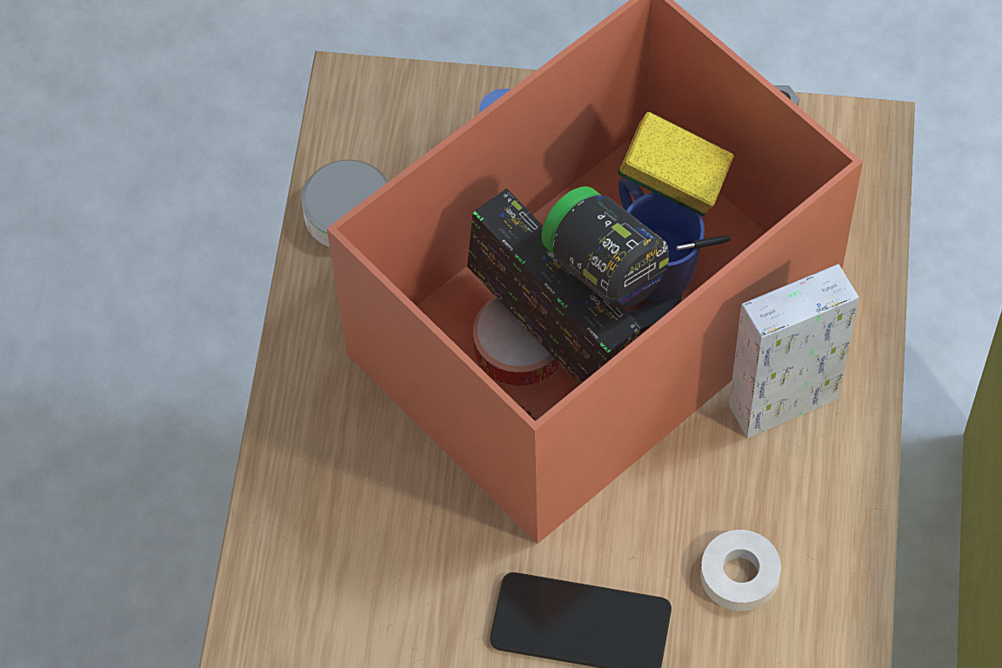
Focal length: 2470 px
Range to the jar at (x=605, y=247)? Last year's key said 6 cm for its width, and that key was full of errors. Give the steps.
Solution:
Actual size ~ 6.9 cm
Edge pixels: (578, 278), (630, 215)
Apparent size = sqrt((630 - 578)**2 + (278 - 215)**2) = 82 px
Distance = focal length * actual size / apparent size = 2470 * 6.9 / 82 = 207.8 cm
